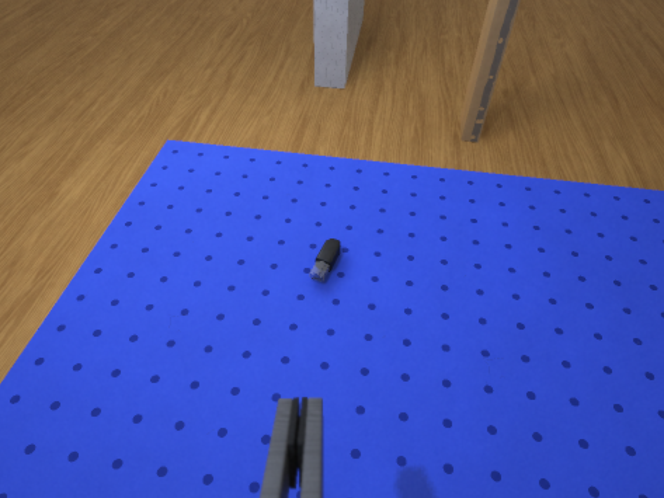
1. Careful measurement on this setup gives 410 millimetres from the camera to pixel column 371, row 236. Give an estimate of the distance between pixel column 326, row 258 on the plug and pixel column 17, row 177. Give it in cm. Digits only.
147.8
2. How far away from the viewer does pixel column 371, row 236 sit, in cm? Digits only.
41
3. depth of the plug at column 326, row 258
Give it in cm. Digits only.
37.2
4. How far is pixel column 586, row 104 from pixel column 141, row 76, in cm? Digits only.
179.2
